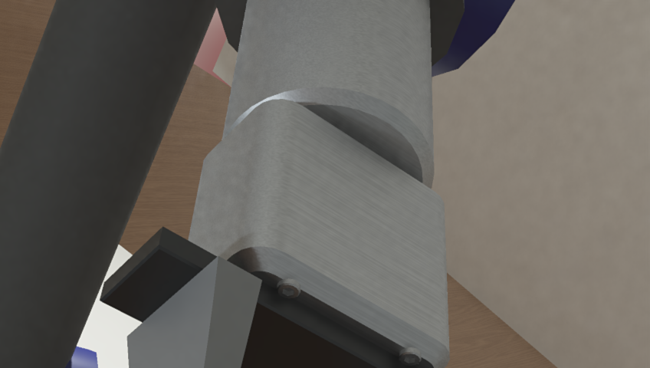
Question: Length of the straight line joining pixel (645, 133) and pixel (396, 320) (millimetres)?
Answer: About 3659 millimeters

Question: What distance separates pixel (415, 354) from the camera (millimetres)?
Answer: About 243 millimeters

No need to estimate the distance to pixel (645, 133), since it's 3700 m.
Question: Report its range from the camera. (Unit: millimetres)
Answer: 3700 m can't be right. It looks like about 3736 millimeters.

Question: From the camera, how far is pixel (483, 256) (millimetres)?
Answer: About 4193 millimeters

